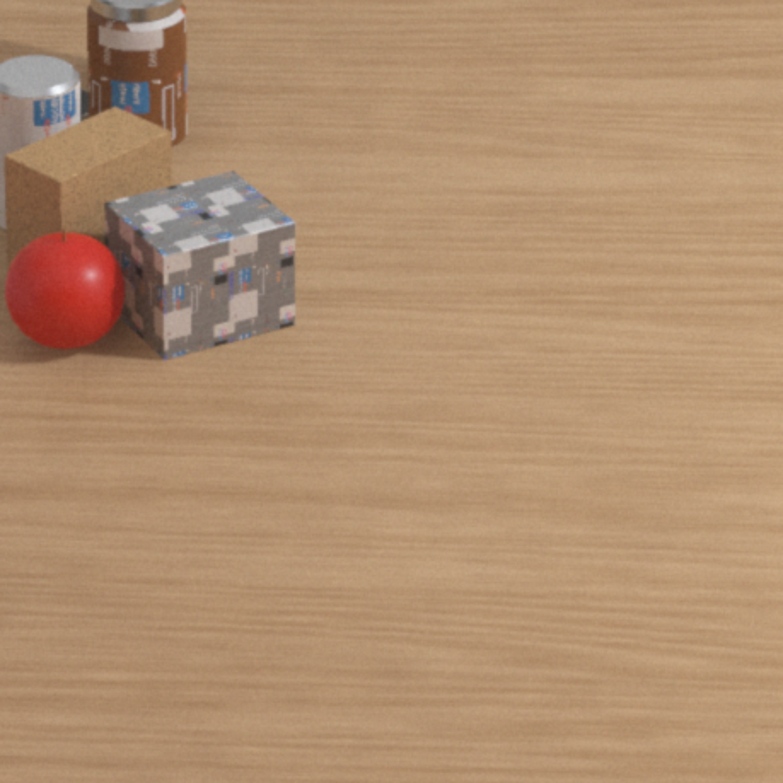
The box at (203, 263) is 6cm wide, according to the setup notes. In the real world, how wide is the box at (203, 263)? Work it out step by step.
Actual size = 6.0 cm (your figure)
So the width is 6.0 cm.
